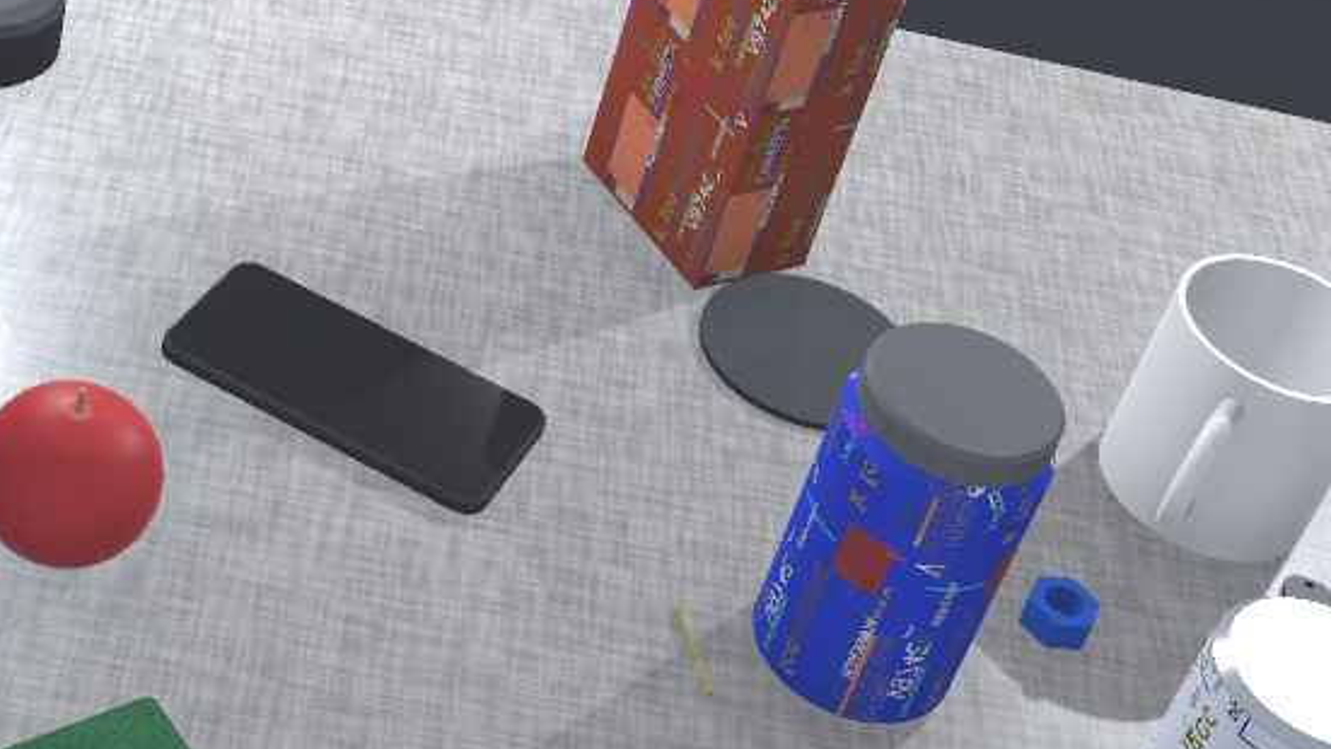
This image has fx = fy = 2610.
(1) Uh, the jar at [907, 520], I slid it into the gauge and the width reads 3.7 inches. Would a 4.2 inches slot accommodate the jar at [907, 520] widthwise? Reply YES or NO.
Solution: YES
